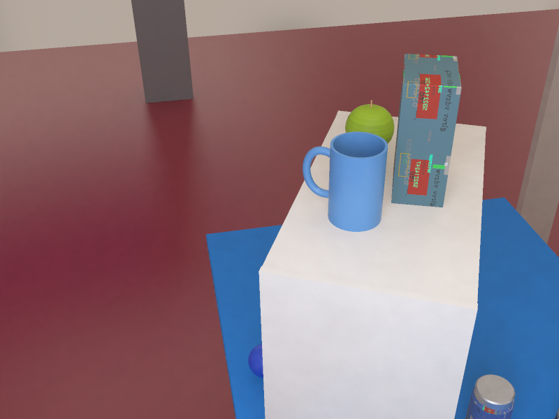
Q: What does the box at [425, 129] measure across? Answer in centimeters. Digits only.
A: 6.5
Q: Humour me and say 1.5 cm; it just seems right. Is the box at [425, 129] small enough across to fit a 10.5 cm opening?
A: Yes.
